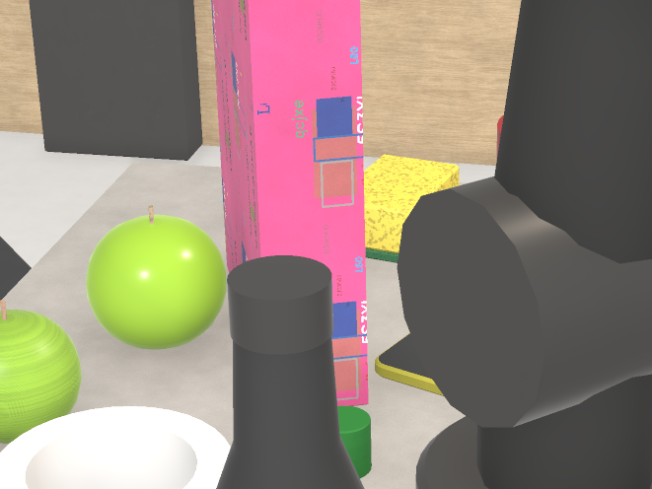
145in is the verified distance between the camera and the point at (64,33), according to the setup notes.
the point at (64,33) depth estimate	145in.
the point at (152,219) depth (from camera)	36in.
